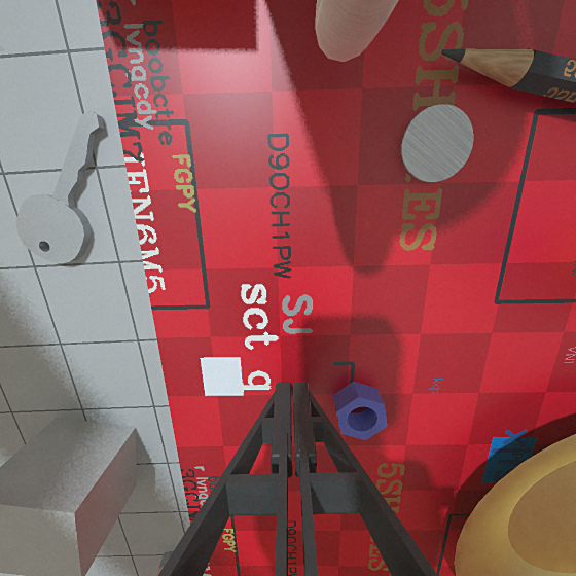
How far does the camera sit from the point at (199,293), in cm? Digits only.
10.4
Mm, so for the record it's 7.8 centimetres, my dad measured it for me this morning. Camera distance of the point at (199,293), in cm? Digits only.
7.8
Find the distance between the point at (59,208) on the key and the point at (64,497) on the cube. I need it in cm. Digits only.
7.6
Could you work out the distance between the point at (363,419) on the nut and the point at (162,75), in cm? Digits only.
11
